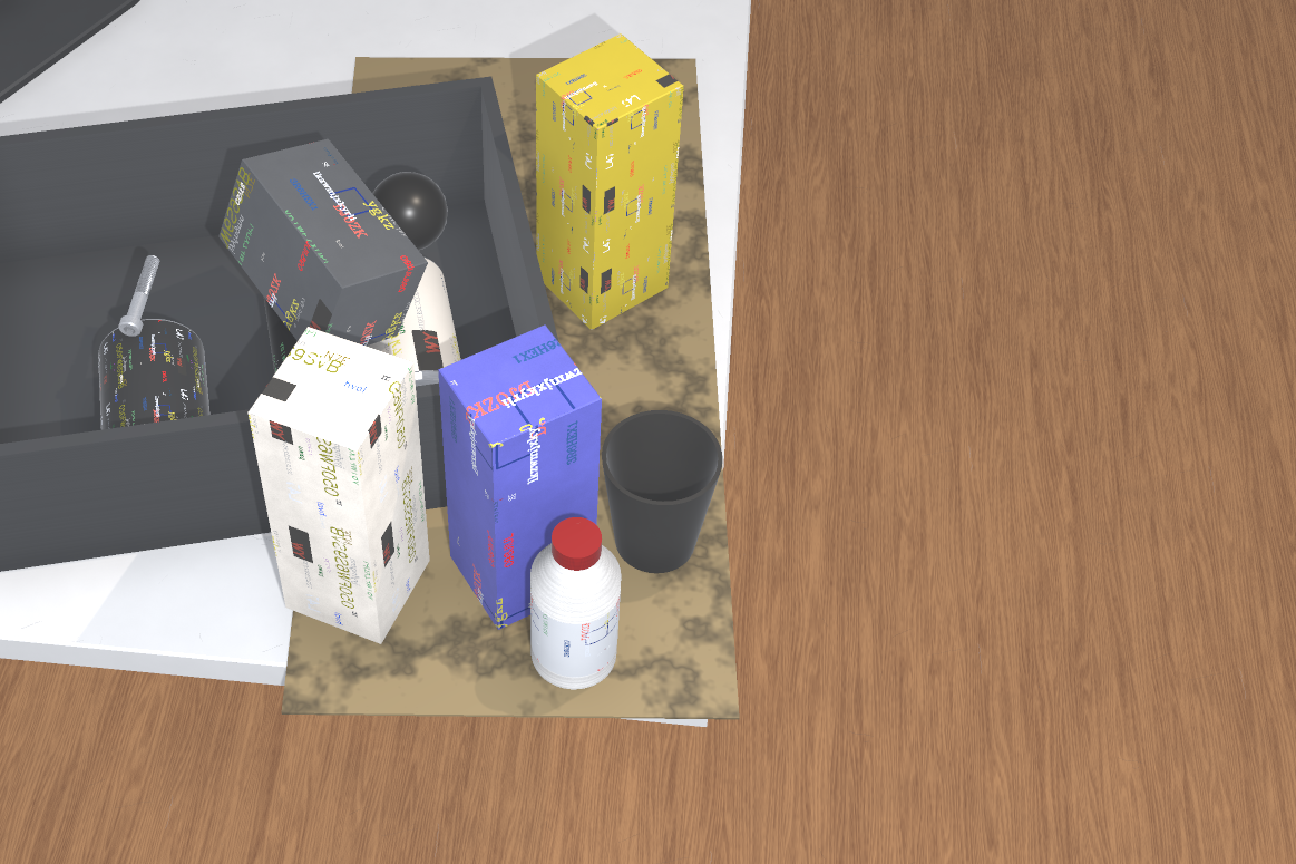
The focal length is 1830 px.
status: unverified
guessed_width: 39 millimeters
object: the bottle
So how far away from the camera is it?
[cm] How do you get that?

Physical size: about 5.3 cm
Endpoints: (530, 603), (619, 603)
Size in the image = 619 - 530 = 89 px
Distance from the camera = focal length * physical size / size in the image = 1830 * 5.3 / 89 = 109.0 cm
